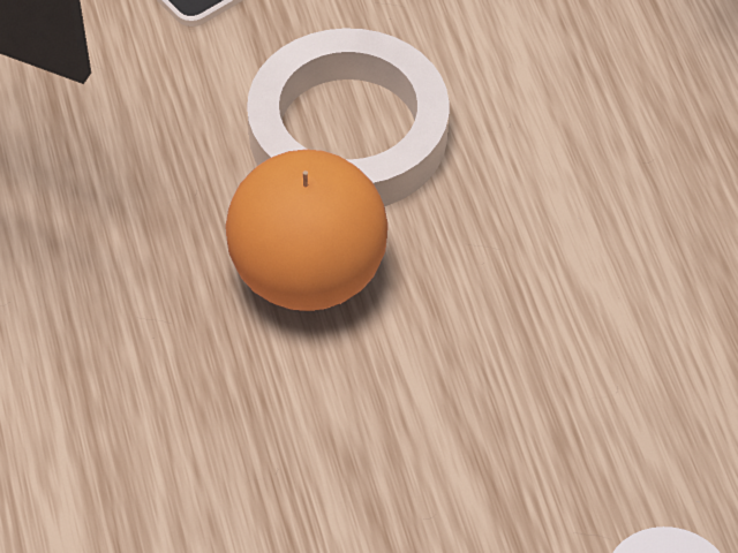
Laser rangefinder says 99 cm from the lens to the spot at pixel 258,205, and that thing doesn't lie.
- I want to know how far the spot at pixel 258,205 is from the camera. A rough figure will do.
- 99 cm
